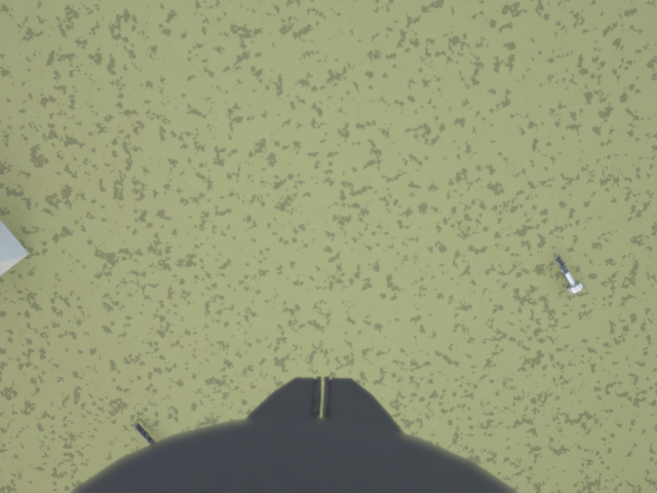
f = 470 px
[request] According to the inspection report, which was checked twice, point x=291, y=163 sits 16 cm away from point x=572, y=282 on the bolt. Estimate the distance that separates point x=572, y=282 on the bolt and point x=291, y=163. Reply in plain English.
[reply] Straight line: 16 cm.
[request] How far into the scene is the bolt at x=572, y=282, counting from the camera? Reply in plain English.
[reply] Depth: 24.8 cm.
